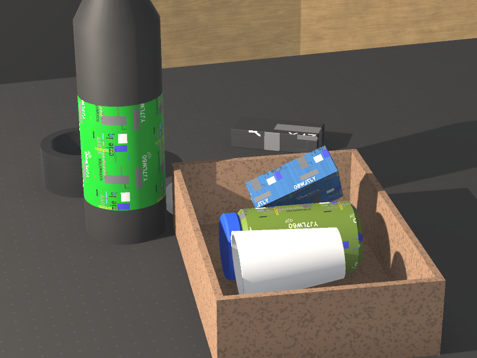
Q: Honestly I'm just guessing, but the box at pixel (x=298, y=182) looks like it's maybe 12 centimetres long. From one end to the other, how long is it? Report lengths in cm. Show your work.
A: Distance from the camera ≈ 123.6 cm
Endpoints: (255, 207), (337, 169)
Size in the image = √((337 − 255)² + (207 − 169)²) = 90 px
Focal length ≈ 1270 px
True size = distance from the camera × size in the image / focal length = 123.6 × 90 / 1270 = 8.8 cm
